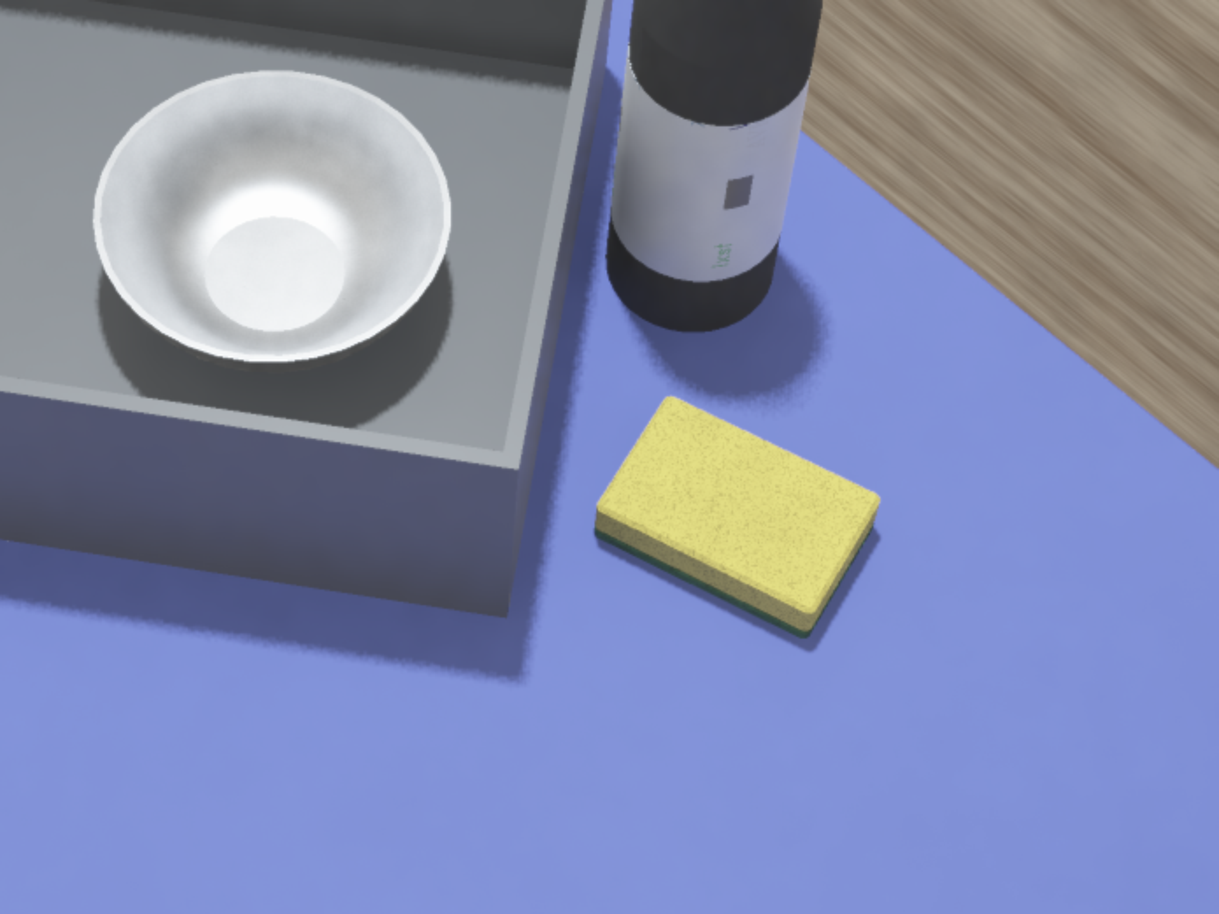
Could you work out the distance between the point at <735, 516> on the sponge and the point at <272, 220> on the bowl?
0.26m
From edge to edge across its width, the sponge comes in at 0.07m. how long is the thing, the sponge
0.11m
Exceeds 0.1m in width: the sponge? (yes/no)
no
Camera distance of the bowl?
1.54m
